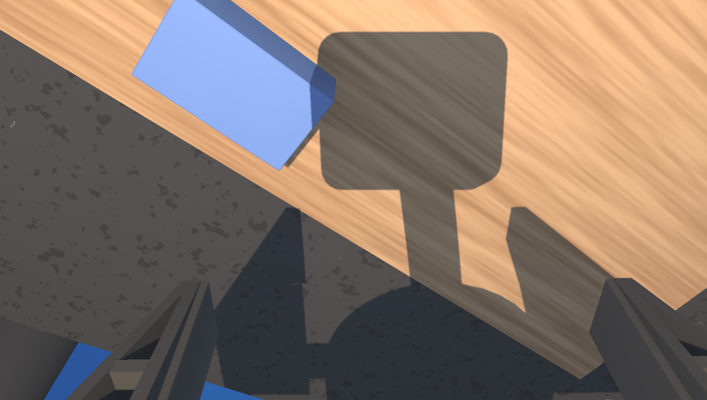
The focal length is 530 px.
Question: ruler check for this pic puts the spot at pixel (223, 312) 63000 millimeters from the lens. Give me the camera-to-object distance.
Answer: That 63000 millimeters doesn't fit this picture. I'd estimate 327 millimeters.

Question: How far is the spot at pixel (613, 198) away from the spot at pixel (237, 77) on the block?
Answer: Roughly 206 millimeters

